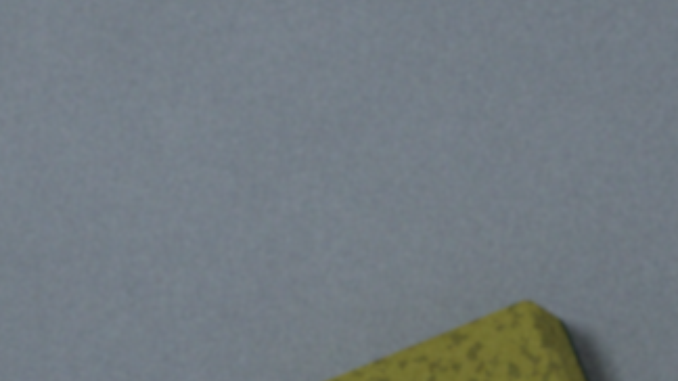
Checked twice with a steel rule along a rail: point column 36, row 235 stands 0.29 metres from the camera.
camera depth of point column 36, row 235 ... 0.29 metres
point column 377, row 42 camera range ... 0.257 metres
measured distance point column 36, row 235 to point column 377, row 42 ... 0.122 metres
